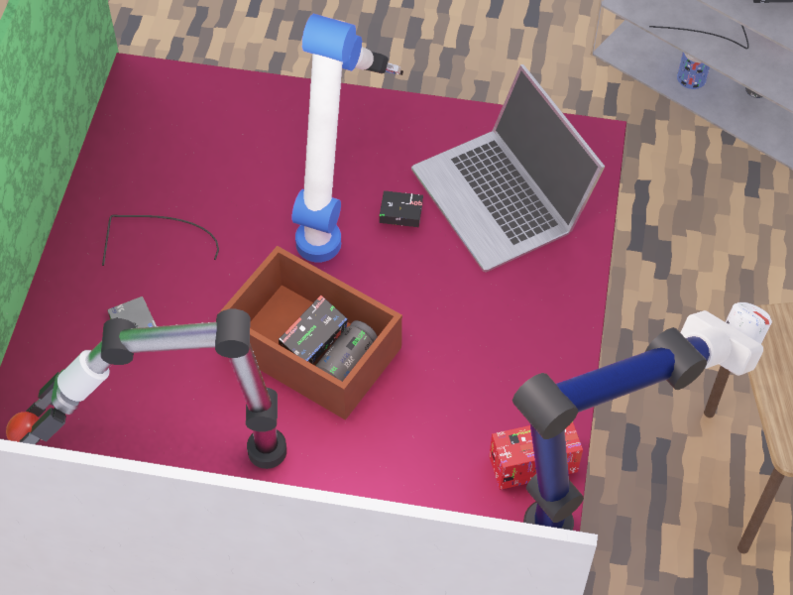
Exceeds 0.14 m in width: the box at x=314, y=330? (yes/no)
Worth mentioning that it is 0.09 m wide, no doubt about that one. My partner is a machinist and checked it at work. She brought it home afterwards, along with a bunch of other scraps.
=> no
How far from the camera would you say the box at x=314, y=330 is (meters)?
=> Depth: 3.34 m.
